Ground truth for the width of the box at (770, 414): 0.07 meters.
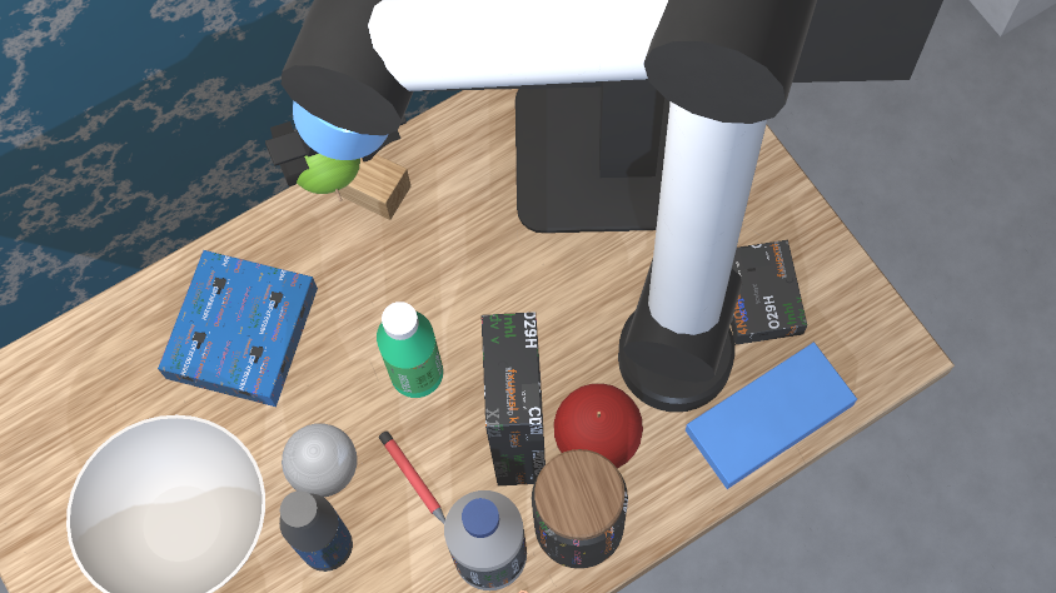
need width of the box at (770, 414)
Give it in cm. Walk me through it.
Actual size = 7.0 cm (your figure)
No estimate is needed, so the answer is 7.0 cm.
